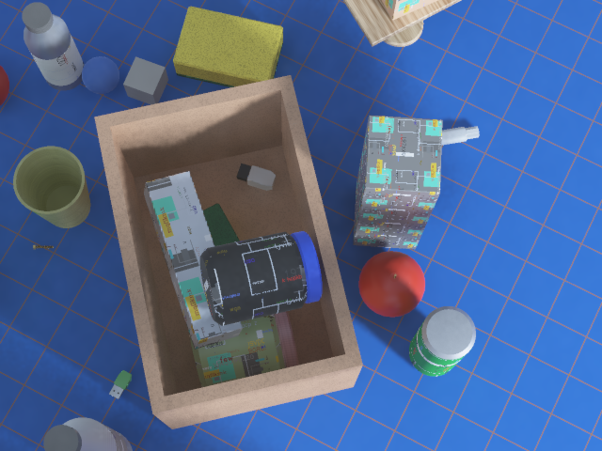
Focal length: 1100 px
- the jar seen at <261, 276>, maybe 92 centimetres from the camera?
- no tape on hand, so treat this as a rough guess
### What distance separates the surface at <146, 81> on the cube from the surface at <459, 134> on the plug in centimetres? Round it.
~36 centimetres

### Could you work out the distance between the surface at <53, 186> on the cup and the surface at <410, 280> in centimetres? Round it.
Somewhere around 41 centimetres.

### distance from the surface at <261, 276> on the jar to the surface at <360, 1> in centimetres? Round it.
I'd say 36 centimetres.

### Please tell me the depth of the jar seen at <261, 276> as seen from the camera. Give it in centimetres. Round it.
The jar seen at <261, 276> sits about 103 centimetres away.

